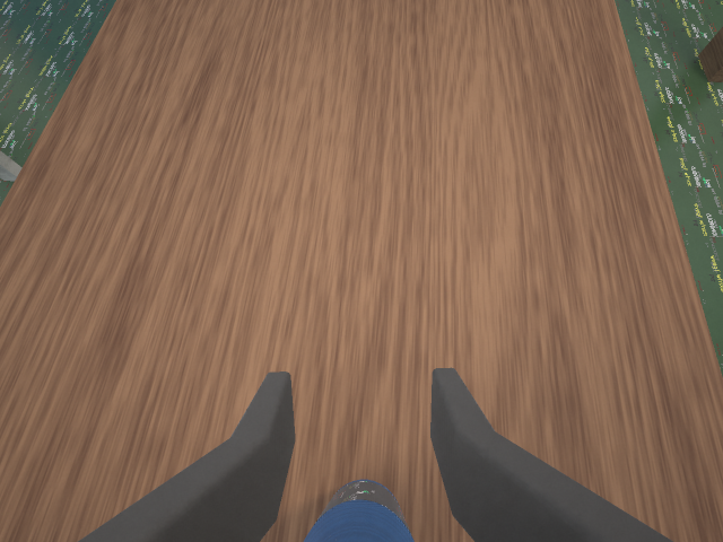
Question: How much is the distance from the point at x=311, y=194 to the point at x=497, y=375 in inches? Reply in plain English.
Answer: As the crow flies, the point at x=311, y=194 to the point at x=497, y=375 is 10.6 inches.

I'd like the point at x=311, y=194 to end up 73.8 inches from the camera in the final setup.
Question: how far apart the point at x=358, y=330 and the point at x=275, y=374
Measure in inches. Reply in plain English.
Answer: From the point at x=358, y=330 to the point at x=275, y=374 it is 10.4 inches.

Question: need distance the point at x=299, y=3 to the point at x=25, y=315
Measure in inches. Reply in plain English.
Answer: A string stretched from the point at x=299, y=3 to the point at x=25, y=315 would measure 21.5 inches.

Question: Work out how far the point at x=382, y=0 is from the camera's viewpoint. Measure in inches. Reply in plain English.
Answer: Measured from the camera, the point at x=382, y=0 is 22.4 inches away.

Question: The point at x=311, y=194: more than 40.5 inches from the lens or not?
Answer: No

